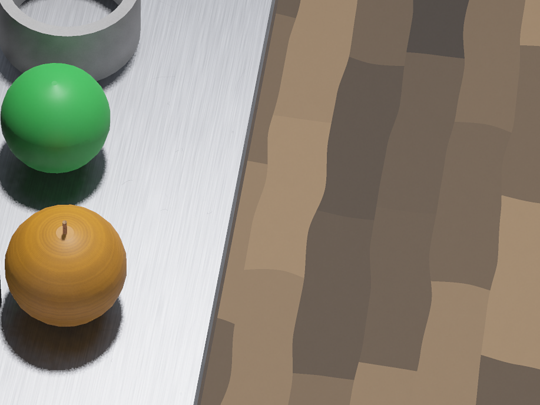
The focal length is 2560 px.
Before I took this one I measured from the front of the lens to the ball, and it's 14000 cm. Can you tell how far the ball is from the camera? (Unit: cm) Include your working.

14000 cm can't be right, so I'll go by the picture.
Real size: about 6.6 cm
Endpoints: (0, 118), (110, 118)
Size in the image = 110 - 0 = 110 px
Distance = focal length * real size / size in the image = 2560 * 6.6 / 110 = 153.6 cm
